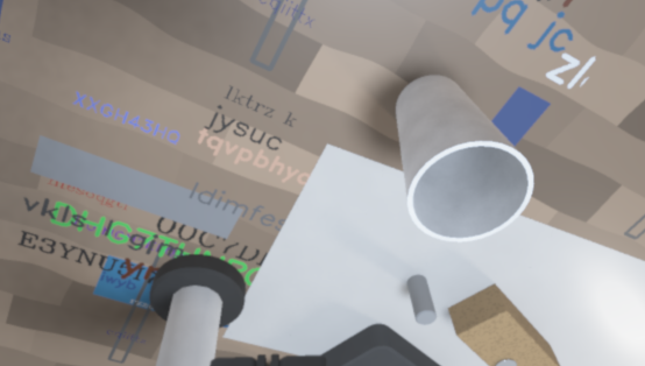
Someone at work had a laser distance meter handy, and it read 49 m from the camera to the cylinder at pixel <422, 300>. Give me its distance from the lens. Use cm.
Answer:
About 49 centimetres, going by the photo. Is 49 m a typo?
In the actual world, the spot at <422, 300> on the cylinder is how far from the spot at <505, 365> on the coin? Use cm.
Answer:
about 14.3 centimetres
